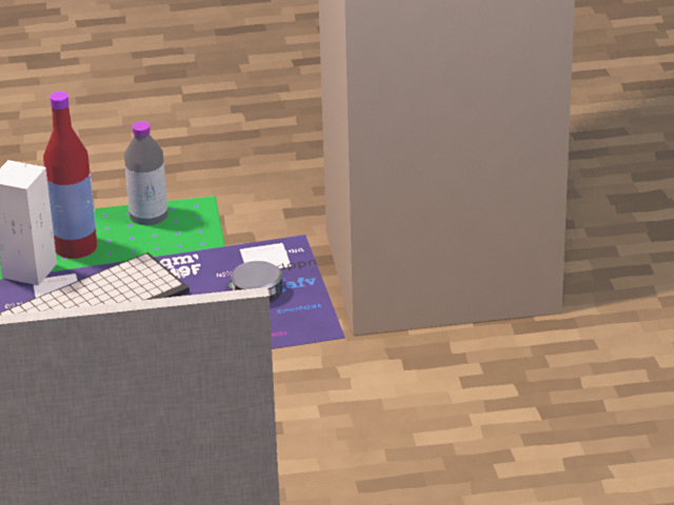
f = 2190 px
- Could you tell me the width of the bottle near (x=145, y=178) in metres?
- roughly 0.07 metres
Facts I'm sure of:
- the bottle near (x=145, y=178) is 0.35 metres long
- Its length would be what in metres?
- 0.35 metres
